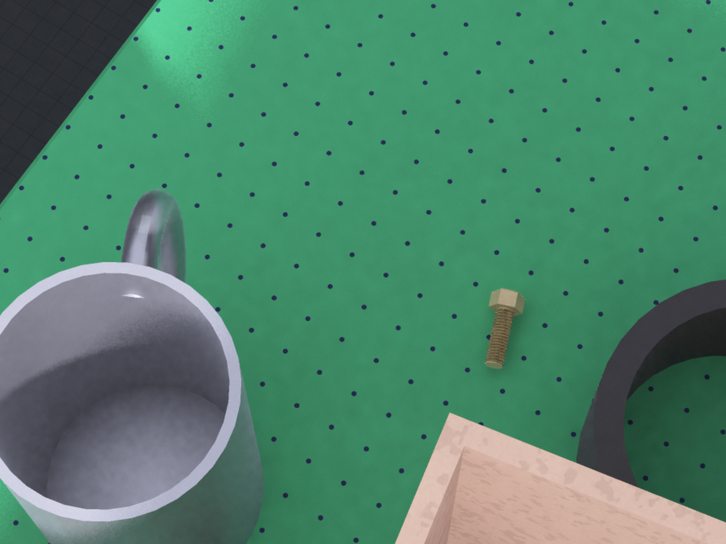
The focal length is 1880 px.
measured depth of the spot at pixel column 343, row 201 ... 61 cm
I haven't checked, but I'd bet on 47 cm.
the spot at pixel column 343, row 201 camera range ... 61 cm
